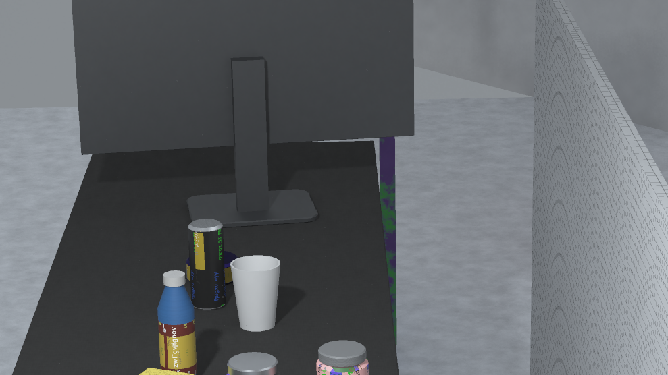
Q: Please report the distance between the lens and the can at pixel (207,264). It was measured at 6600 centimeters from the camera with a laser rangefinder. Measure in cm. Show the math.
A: 6600 centimeters can't be right, so I'll go by the picture.
Actual size ≈ 5.1 cm
Edges: (190, 265), (224, 263)
Size in the image = √((224 − 190)² + (265 − 263)²) = 34 px
Focal length ≈ 2020 px
Distance = focal length × actual size ÷ size in the image = 2020 × 5.1 ÷ 34 = 303.0 cm
